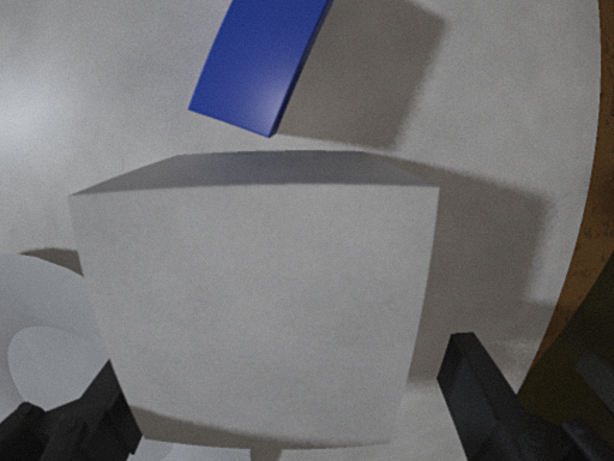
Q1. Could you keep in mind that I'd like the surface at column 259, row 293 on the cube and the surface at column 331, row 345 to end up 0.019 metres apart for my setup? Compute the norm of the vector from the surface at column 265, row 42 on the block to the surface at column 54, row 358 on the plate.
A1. 0.173 metres

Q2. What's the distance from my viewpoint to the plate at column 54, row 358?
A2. 0.13 metres

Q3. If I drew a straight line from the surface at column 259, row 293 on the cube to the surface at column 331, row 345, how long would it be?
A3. 0.017 metres

